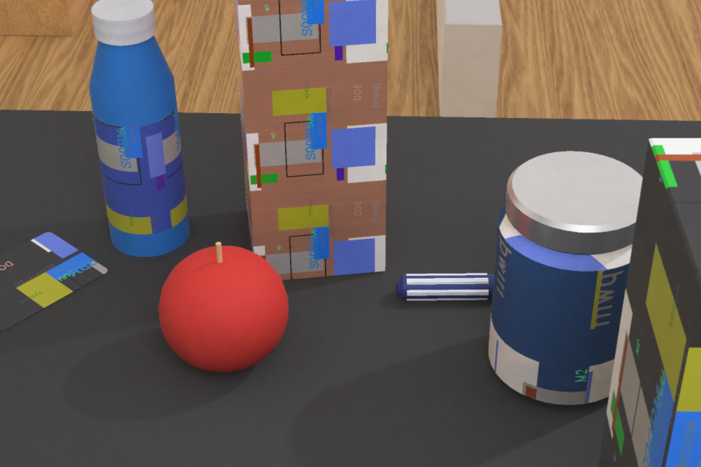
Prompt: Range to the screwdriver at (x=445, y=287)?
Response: 24.5 in

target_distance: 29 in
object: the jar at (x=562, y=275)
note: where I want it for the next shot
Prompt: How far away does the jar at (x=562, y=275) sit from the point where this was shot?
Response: 20.4 in

